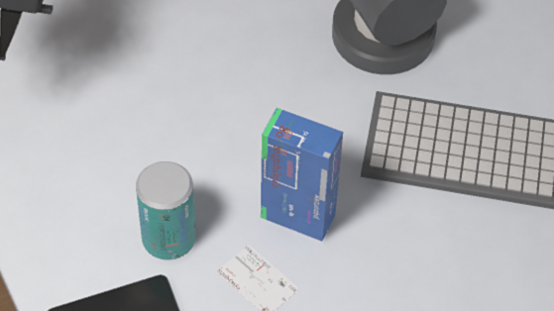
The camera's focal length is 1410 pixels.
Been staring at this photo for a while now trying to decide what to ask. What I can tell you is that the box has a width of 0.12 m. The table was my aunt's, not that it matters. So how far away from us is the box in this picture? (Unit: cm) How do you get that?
True span ≈ 12.0 cm (from the question)
Endpoints: (261, 171), (338, 178)
Span in pixels = √((338 - 261)² + (178 - 171)²) = 77 px
Depth = focal length × true span / span in pixels = 1410 × 12.0 / 77 = 219.7 cm
